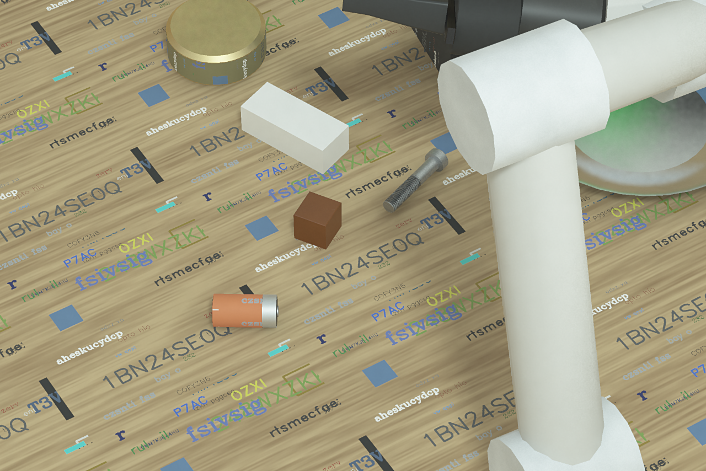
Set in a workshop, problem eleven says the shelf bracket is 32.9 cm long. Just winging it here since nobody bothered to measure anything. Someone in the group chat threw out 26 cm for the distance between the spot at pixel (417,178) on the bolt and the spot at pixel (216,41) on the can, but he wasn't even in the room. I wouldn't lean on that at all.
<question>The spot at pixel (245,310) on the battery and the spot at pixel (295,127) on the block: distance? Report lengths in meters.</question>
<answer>0.2</answer>
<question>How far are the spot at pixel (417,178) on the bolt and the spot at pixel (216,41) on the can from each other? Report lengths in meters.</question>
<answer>0.22</answer>
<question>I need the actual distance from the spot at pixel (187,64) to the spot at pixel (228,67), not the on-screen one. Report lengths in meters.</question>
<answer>0.03</answer>
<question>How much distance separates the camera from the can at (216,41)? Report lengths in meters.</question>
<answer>2.34</answer>
